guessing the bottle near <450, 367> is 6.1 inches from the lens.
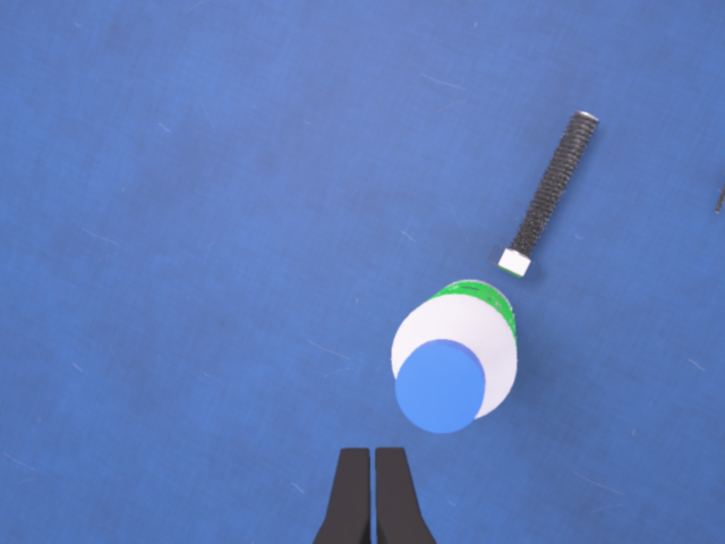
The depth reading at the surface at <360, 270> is 14.8 inches.
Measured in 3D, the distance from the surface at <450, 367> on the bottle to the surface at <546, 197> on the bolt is 6.5 inches.
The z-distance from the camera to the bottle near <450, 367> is 7.9 inches.
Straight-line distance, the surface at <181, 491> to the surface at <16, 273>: 7.7 inches.
